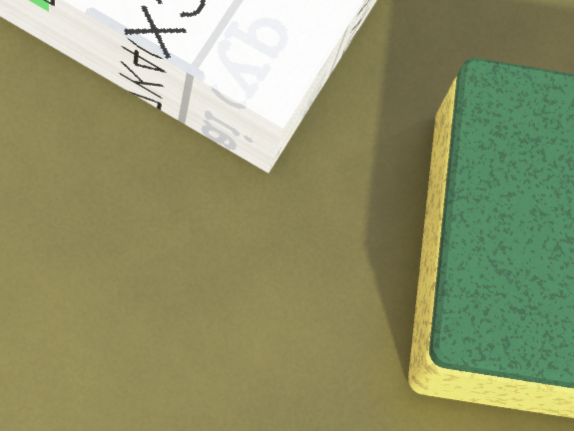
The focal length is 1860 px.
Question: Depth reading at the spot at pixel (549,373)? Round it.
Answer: 14 inches

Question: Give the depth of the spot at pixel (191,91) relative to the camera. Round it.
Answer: 14 inches

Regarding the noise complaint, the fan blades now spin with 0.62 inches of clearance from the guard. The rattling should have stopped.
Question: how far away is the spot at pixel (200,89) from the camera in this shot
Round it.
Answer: 14 inches

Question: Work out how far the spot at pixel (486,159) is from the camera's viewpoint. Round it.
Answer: 14 inches

